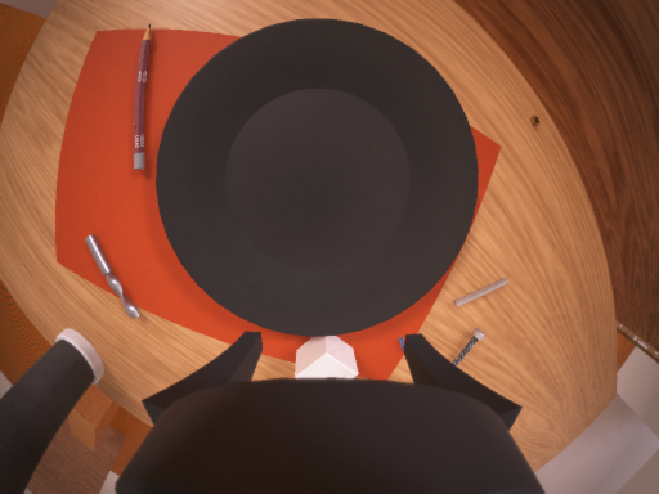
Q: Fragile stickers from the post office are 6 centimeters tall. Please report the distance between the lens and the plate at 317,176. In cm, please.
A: Approximately 19.2 centimeters.
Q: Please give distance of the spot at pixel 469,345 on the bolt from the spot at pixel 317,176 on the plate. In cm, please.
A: Approximately 23.8 centimeters.
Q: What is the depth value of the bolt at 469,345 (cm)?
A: Approximately 24.9 centimeters.
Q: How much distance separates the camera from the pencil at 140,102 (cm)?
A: Approximately 15.7 centimeters.
